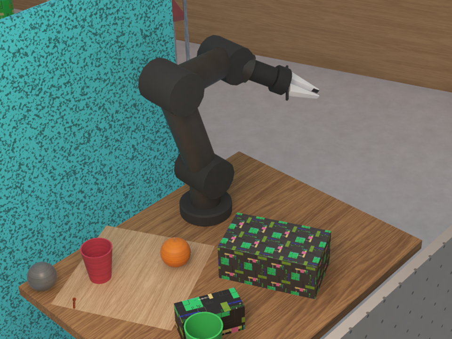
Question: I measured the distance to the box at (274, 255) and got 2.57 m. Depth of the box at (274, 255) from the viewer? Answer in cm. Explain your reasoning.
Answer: Distance = 257.0 cm, as given
No estimate is needed, so the answer is 257.0 cm.
